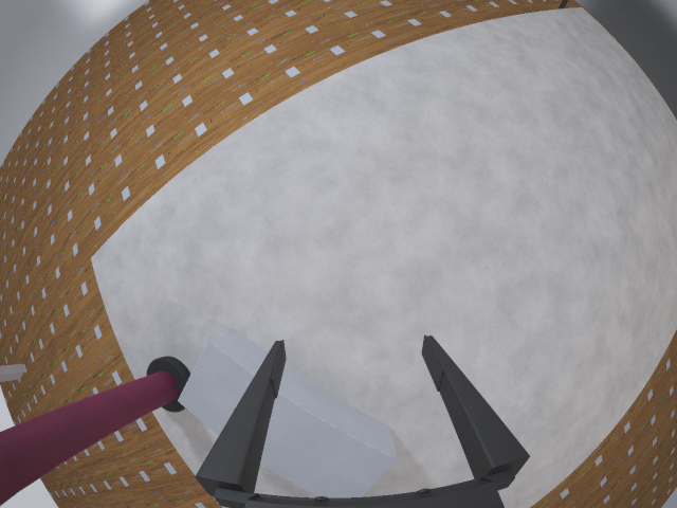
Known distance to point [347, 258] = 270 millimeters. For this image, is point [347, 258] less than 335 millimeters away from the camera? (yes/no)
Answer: yes
